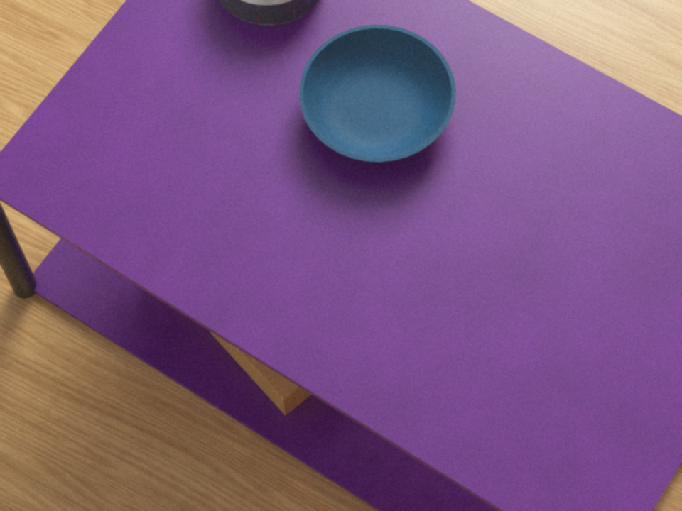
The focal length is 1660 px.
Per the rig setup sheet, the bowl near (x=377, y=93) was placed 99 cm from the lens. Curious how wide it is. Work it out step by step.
Distance = 99.0 cm, as given
Edge pixels: (299, 93), (455, 93)
Apparent span = 455 - 299 = 156 px
True span = distance · apparent span / focal length = 99.0 · 156 / 1660 = 9.3 cm
